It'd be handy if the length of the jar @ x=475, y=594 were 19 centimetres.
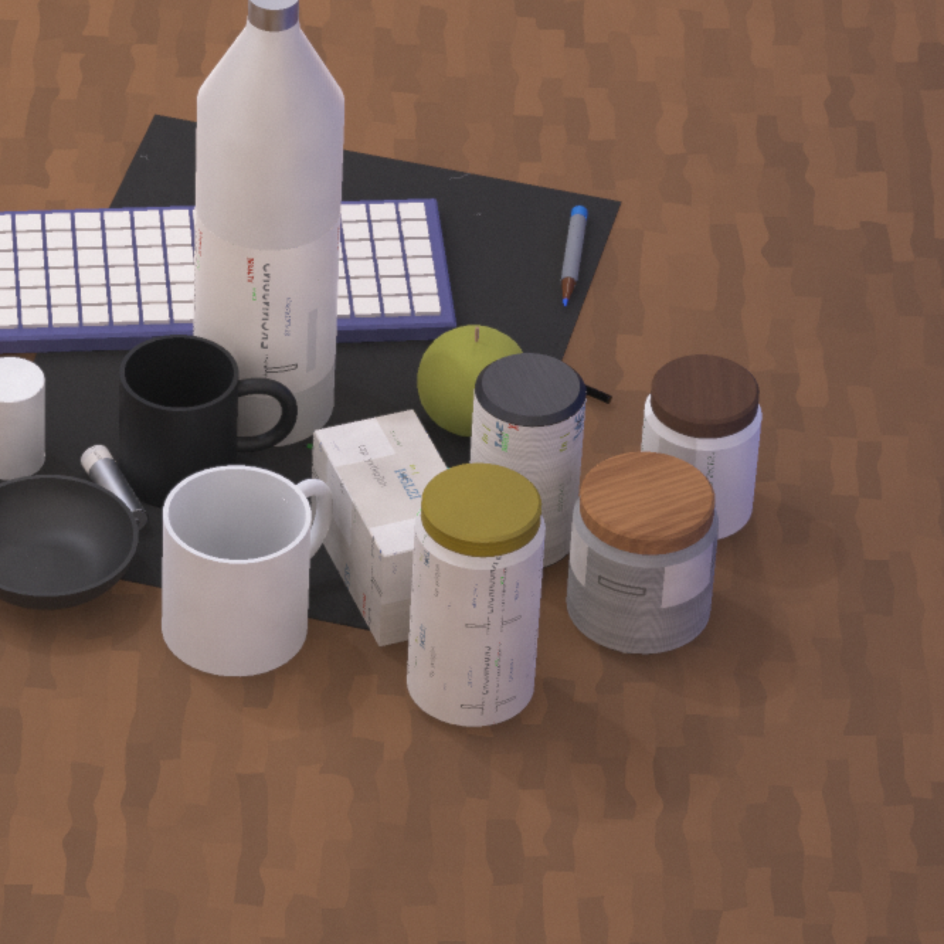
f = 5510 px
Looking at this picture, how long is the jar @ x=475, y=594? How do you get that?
Distance ≈ 317.3 cm
Endpoints: (466, 724), (484, 464)
Span in the image = √((484 − 466)² + (724 − 464)²) = 261 px
True span = distance × span in the image ÷ focal length = 317.3 × 261 ÷ 5510 = 15.0 cm
